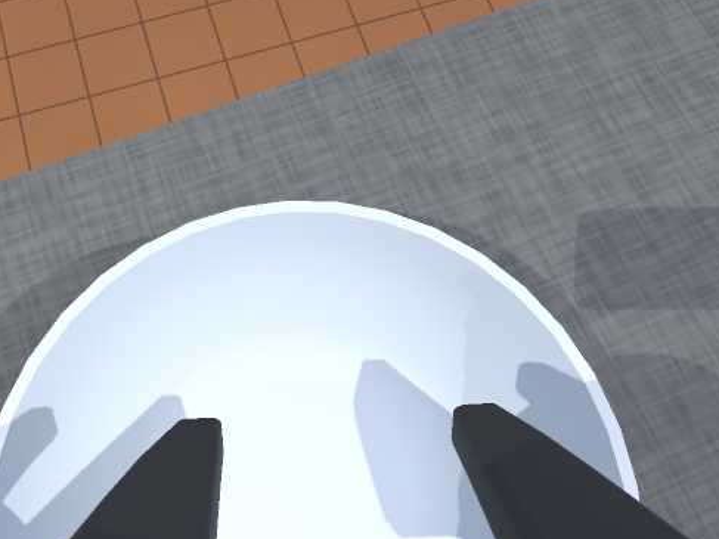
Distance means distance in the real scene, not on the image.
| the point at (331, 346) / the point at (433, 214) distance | 5.5 cm |
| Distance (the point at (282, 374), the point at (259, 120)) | 8.5 cm |
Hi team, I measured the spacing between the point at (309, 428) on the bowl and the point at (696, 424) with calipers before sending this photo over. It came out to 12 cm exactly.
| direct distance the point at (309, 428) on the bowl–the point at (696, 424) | 12 cm |
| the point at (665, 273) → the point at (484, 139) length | 7.5 cm |
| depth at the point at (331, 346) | 19.4 cm |
